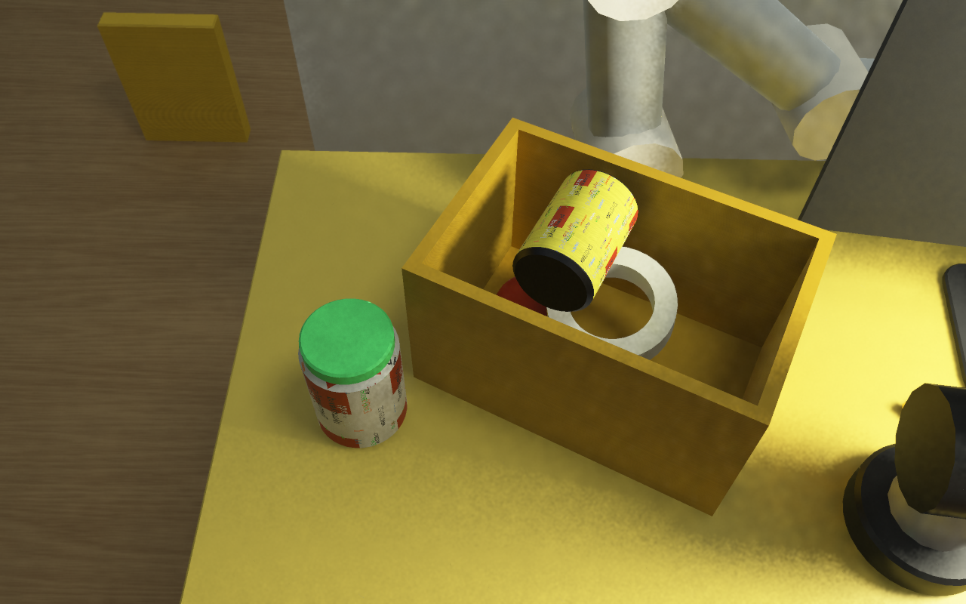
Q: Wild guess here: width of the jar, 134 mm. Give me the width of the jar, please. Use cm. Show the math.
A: Depth ~ 68.0 cm
Endpoints: (306, 381), (401, 365)
Size in the image = sqrt((401 - 306)**2 + (381 - 365)**2) = 96 px
Focal length ~ 830 px
True size = depth * size in the image / focal length = 68.0 * 96 / 830 = 7.9 cm
